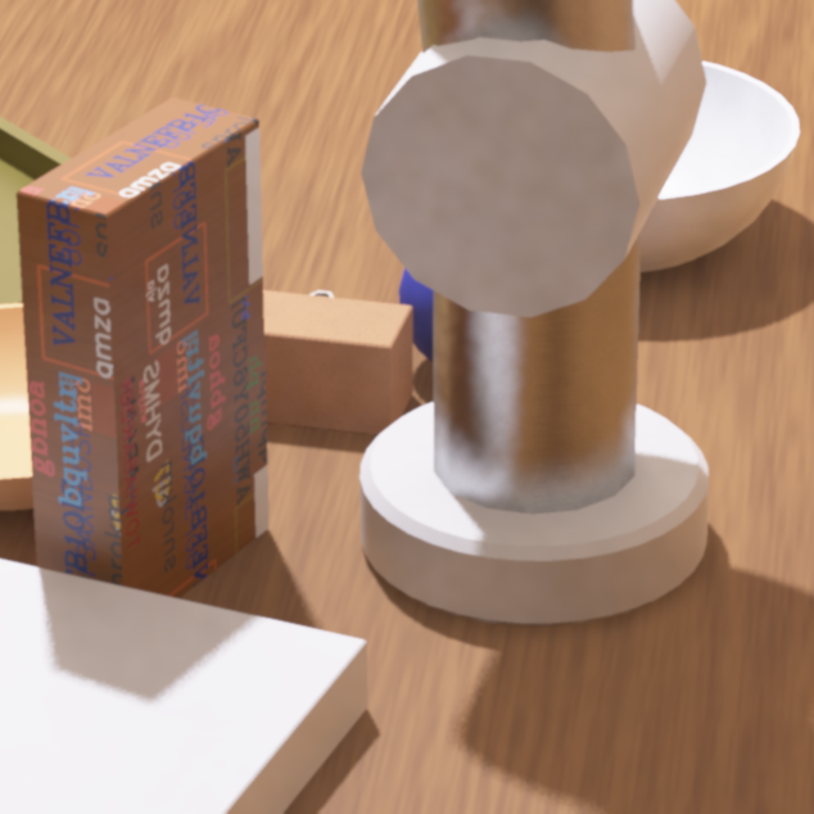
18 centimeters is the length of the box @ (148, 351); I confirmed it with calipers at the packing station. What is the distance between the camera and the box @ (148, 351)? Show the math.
Real span = 18.0 cm (from the question)
Edges: (137, 119), (148, 590)
Span in pixels = sqrt((148 - 137)^2 + (590 - 119)^2) = 471 px
Focal length ≈ 3860 px
Distance = focal length * real span / span in pixels = 3860 * 18.0 / 471 = 147.5 cm
